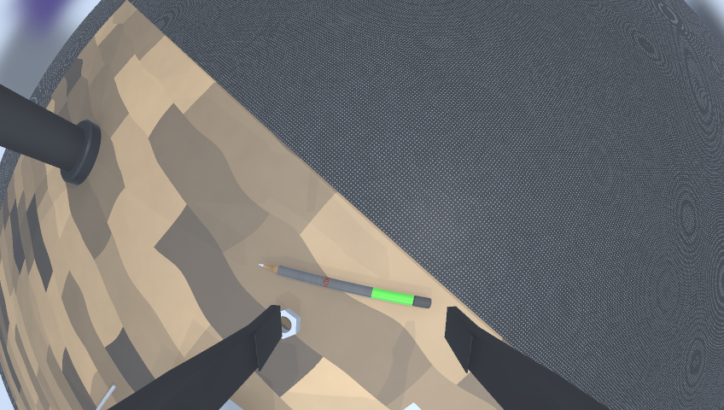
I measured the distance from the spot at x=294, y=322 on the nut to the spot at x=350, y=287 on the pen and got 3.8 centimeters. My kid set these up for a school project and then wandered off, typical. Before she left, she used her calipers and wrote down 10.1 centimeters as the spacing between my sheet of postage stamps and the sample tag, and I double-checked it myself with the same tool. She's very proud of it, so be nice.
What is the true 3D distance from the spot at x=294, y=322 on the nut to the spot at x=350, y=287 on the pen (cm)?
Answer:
3.8 cm
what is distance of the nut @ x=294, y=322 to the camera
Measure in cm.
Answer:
approximately 15.2 cm
